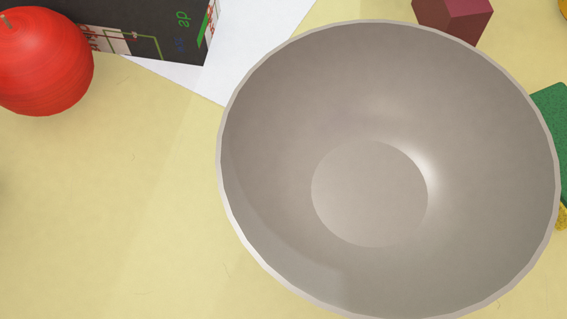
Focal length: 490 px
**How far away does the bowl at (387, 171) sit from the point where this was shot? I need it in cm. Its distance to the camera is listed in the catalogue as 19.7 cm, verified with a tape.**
19.7 cm

